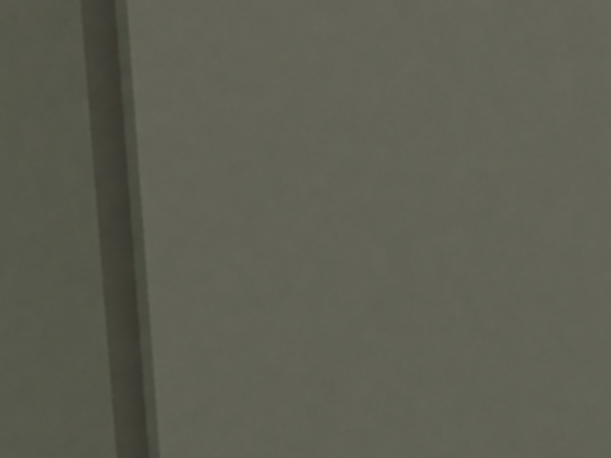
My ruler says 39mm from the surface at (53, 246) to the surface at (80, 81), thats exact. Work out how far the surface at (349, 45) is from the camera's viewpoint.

304mm

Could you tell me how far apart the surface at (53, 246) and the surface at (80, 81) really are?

39mm

